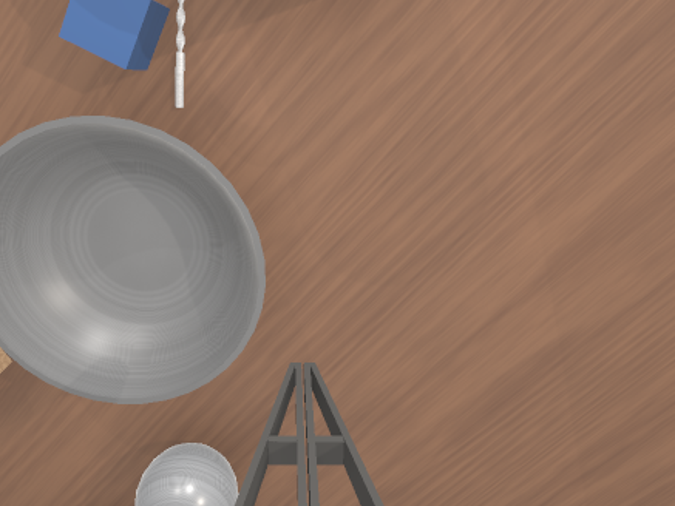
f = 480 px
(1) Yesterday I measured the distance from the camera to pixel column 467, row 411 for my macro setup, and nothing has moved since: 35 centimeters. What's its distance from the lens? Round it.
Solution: You said it's 35 centimeters.
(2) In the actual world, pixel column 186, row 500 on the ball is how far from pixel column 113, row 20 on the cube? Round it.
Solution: I get 27 centimeters.
